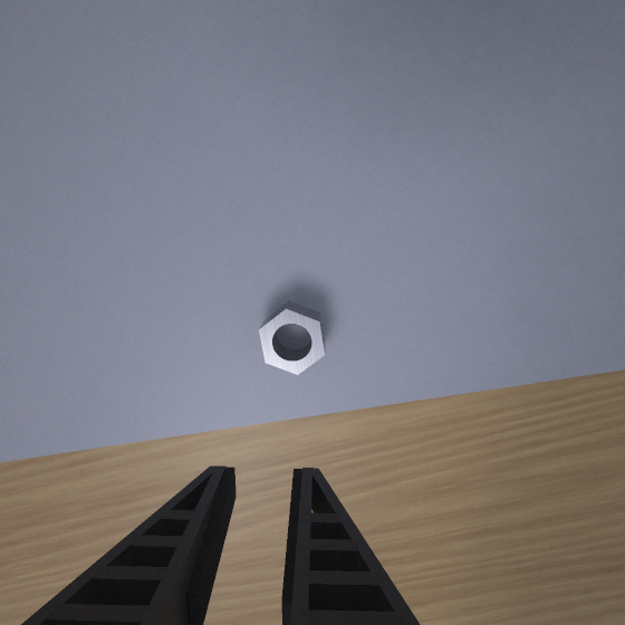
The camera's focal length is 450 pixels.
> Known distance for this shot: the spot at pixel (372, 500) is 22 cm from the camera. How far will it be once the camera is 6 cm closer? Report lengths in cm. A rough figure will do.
It works out to 16 cm.
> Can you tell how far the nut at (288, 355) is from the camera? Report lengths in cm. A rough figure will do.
Depth: 19 cm.
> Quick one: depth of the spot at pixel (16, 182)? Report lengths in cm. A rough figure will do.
The camera is 18 cm from the spot at pixel (16, 182).
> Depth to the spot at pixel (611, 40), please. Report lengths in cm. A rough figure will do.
That's 16 cm.
